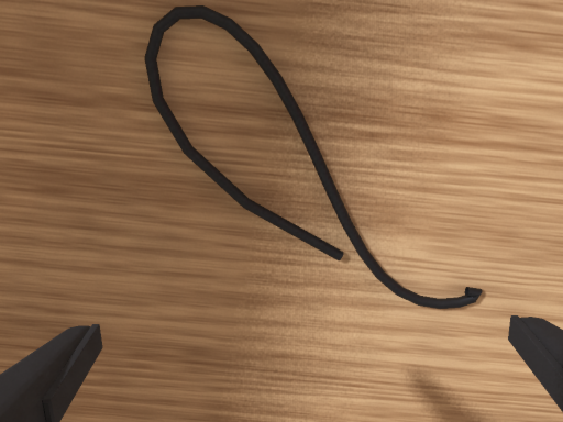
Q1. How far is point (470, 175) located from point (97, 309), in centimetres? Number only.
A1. 16.4

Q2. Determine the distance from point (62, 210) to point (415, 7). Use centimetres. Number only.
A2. 15.5

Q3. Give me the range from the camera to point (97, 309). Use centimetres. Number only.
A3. 23.1

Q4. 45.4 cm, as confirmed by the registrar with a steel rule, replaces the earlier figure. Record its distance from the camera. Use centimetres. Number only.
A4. 45.4

